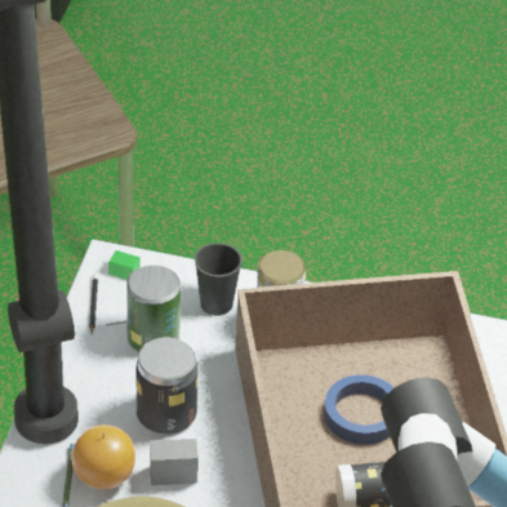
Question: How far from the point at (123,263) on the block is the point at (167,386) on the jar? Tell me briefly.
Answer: Looks like 0.31 metres.

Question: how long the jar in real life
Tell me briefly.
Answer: 0.13 metres, roughly.

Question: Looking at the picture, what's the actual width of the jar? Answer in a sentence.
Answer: I'd estimate 0.08 metres.

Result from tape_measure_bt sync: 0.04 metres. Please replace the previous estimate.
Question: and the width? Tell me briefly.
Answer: 0.04 metres

